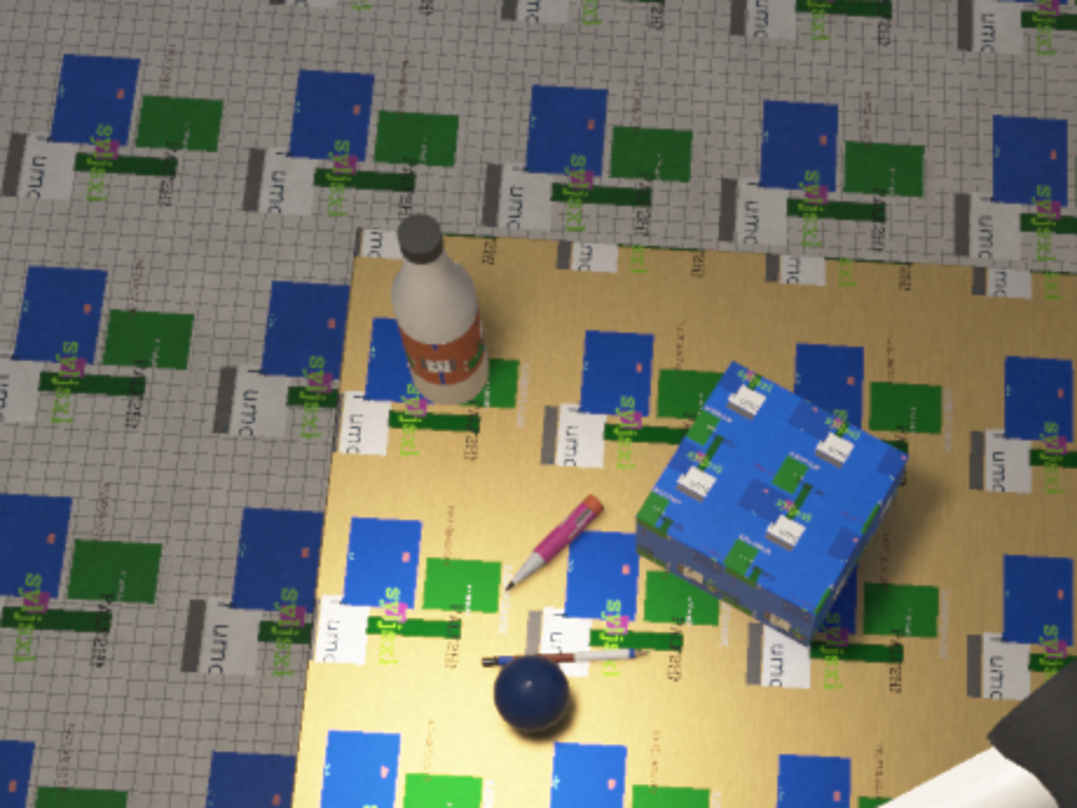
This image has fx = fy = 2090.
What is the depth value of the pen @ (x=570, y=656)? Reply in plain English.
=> 157 centimeters or so.
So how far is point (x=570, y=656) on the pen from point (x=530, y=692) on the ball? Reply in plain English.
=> 7 centimeters or so.
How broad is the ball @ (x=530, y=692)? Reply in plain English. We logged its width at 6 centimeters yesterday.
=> 6 centimeters
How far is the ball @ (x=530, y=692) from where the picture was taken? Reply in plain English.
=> 163 centimeters from the camera.
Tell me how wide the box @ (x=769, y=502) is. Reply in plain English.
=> 17 centimeters wide.
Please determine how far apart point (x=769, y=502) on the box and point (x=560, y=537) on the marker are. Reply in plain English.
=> 18 centimeters
